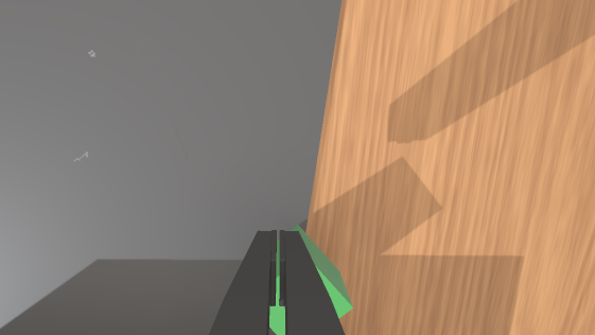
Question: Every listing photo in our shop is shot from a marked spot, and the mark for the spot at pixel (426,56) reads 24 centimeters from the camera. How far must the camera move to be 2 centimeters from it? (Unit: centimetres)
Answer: 22

